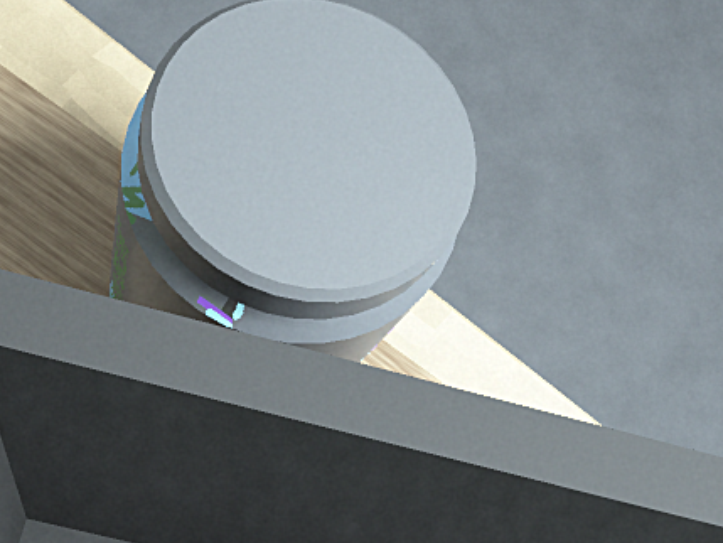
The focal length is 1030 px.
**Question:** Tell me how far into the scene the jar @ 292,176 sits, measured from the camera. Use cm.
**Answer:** 20.5 centimetres.

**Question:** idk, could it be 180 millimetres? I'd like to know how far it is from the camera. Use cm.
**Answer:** 20.5 centimetres.

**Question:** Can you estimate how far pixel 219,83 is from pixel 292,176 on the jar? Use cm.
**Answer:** 2.5 centimetres.

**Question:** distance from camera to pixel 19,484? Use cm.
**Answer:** 21.9 centimetres.

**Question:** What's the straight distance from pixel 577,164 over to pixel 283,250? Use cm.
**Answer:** 109.3 centimetres.

